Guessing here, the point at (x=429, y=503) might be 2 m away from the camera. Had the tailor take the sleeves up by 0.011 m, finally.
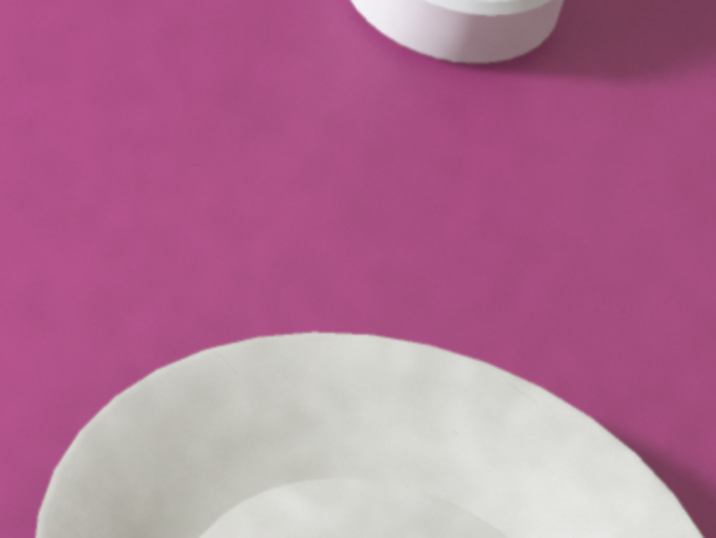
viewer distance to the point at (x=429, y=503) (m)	1.69
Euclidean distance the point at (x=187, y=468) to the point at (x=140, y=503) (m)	0.03
